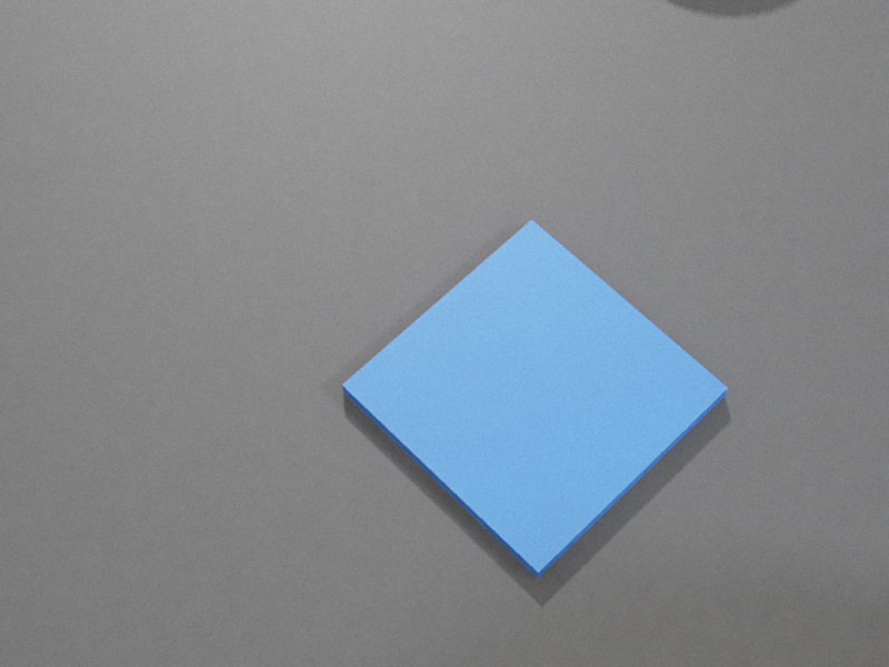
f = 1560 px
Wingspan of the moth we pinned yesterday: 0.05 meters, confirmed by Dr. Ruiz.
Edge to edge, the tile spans 0.054 meters.
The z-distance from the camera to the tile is 0.308 meters.
